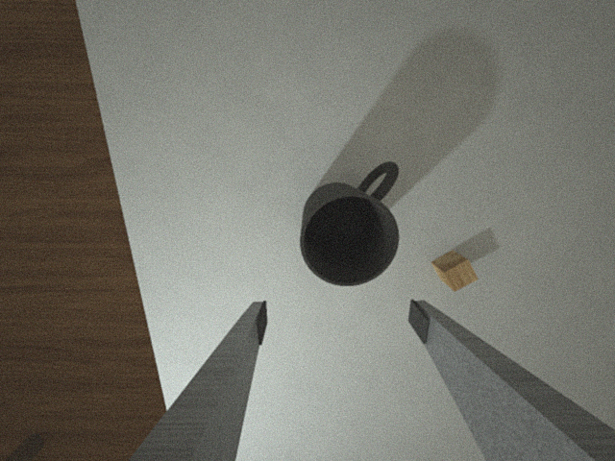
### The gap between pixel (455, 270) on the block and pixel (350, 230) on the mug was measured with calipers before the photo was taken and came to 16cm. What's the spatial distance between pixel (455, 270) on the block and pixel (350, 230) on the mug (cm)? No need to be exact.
16cm

